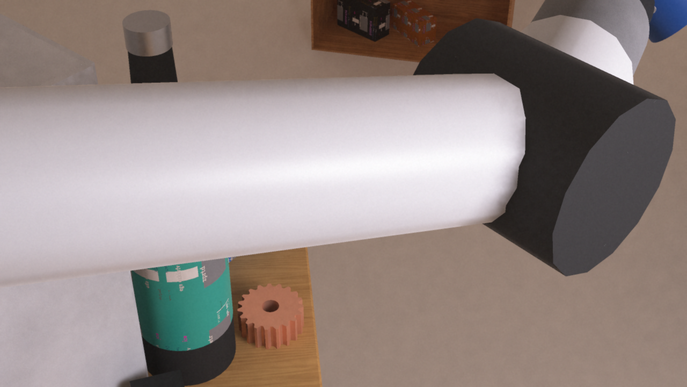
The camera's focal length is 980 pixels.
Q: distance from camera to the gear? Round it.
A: 0.81 m
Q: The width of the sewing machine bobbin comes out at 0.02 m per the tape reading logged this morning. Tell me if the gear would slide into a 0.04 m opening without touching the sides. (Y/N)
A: N
